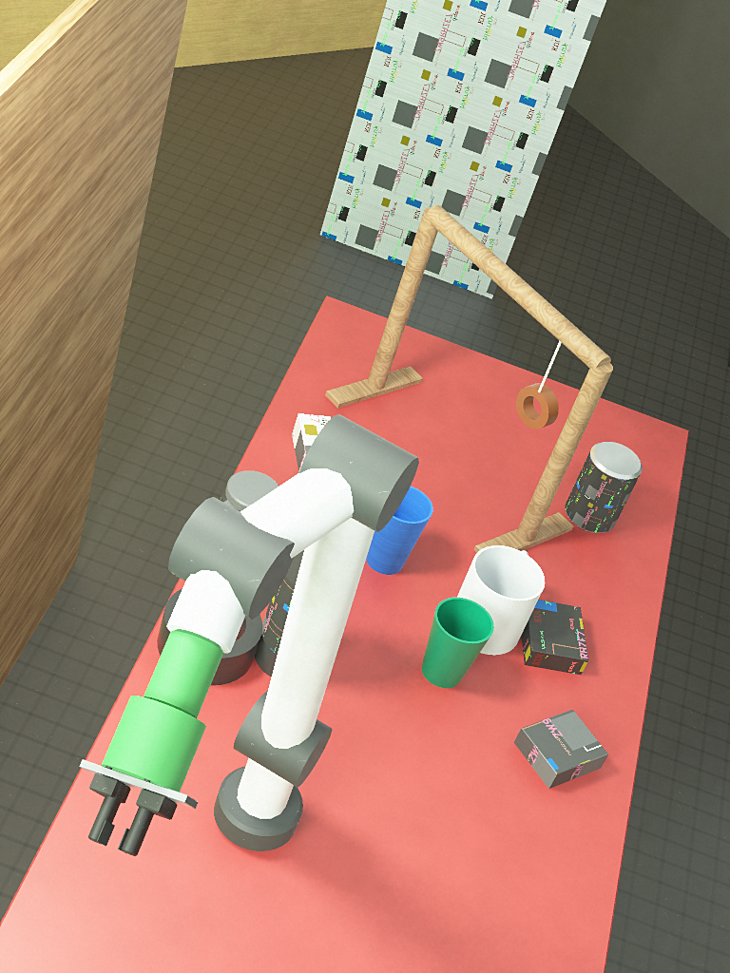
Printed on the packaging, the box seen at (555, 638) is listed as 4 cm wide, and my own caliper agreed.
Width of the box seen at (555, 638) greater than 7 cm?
no
